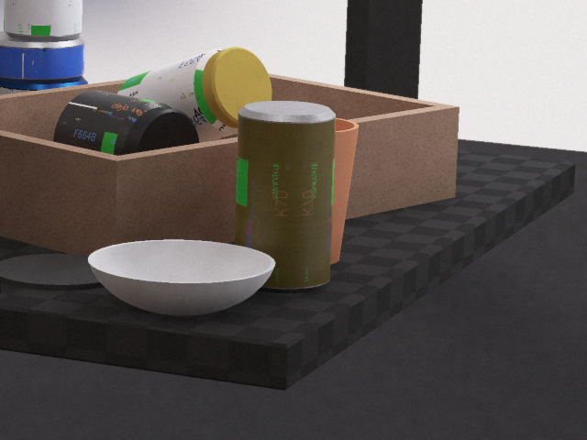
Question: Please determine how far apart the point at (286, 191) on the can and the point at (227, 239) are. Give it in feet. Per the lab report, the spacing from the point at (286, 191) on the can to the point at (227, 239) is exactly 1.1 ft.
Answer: 1.1

